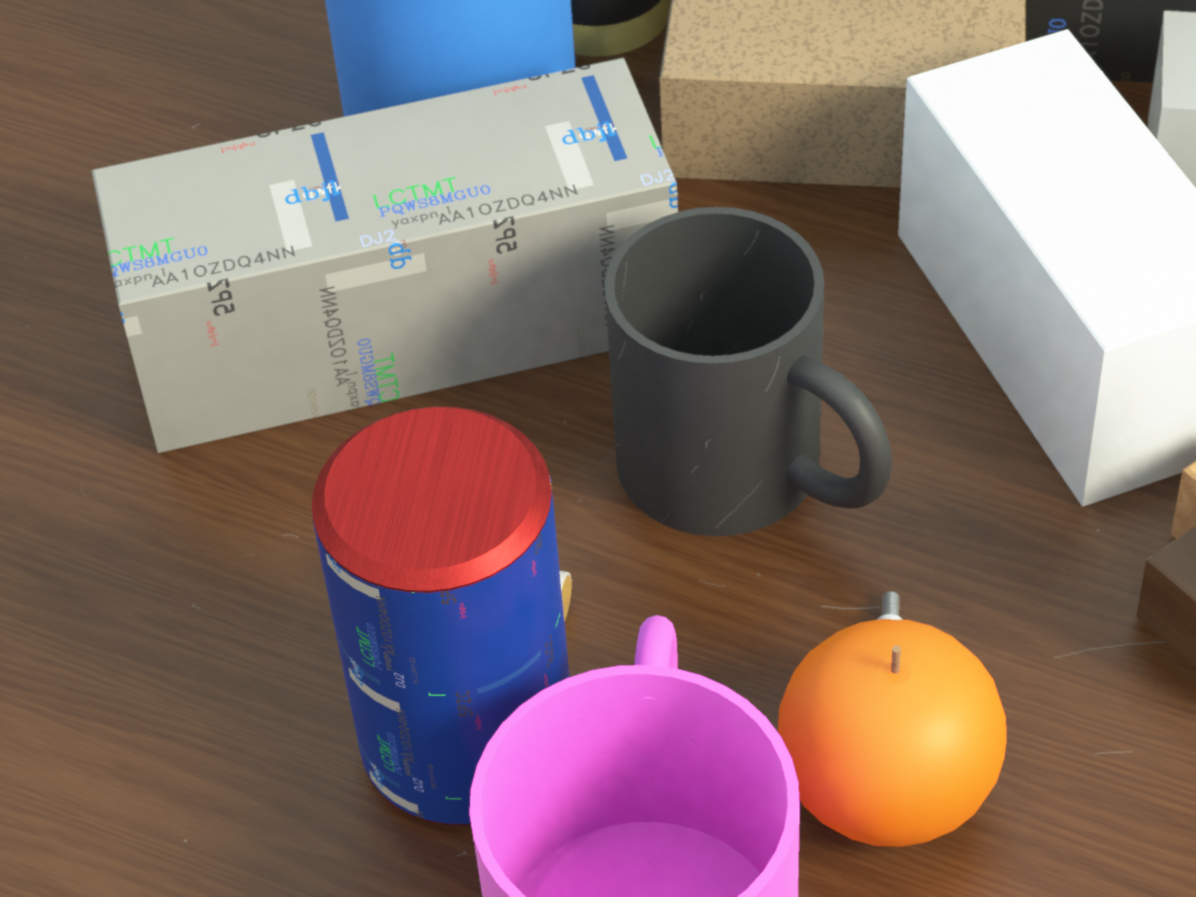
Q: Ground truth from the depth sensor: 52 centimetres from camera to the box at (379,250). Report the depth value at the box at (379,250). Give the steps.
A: Distance ≈ 52.0 cm (your figure)
There's nothing to calculate: the depth is 52.0 cm.
